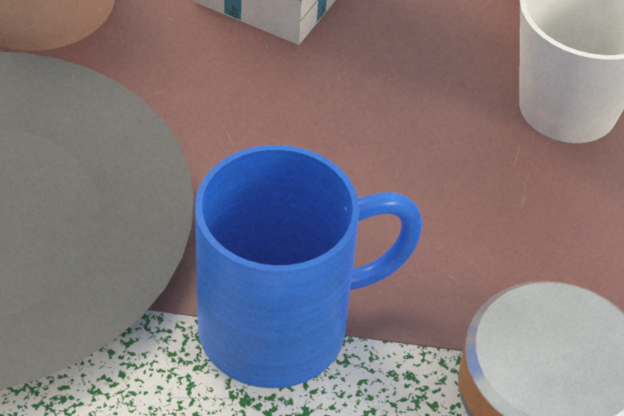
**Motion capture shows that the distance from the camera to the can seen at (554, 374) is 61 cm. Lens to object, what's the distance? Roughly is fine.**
61 cm

